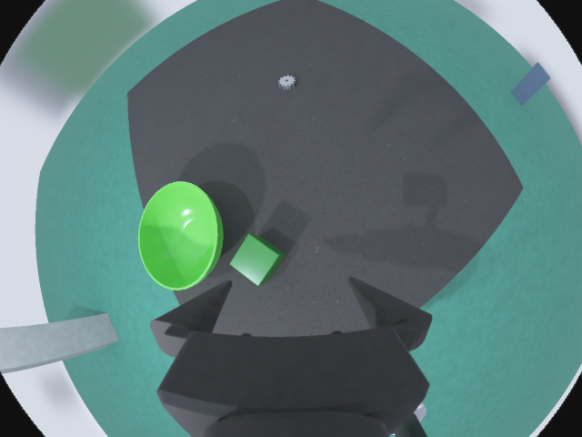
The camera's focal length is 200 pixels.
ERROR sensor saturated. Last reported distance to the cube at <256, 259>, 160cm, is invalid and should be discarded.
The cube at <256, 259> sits 24.5cm from the camera.
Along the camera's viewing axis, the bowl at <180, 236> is 31.4cm out.
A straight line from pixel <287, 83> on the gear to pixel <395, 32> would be 186.3cm long.
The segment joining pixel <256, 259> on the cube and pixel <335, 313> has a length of 13.6cm.
